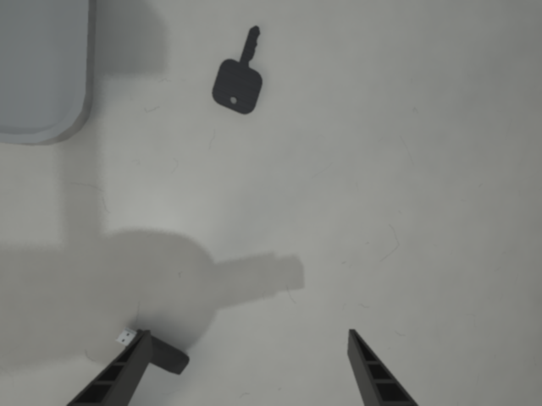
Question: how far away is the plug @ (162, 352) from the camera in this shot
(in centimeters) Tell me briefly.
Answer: Close to 16.2 cm.

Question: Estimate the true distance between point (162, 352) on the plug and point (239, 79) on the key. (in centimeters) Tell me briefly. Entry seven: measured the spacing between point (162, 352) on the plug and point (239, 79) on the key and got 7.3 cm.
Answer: 7.3 cm, going by the figure you gave.

